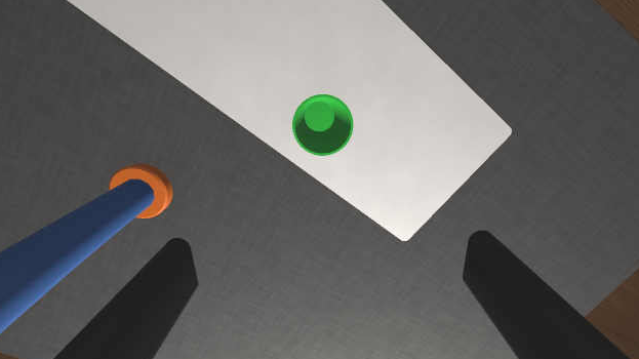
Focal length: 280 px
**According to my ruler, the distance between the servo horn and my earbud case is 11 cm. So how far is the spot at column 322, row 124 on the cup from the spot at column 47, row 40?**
~39.8 cm.

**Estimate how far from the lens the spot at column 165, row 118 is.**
~43.3 cm.

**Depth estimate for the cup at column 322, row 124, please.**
~44.2 cm.

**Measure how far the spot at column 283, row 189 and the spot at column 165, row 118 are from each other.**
~21.1 cm.

